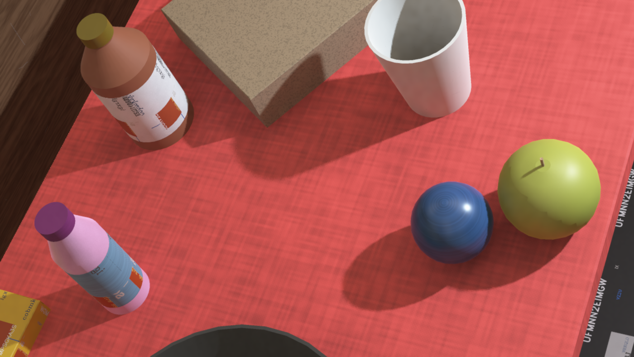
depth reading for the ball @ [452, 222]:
863mm
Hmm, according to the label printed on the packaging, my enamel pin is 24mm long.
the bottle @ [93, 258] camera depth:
909mm
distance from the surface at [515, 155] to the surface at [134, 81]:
351mm
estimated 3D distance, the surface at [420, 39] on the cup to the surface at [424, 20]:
23mm
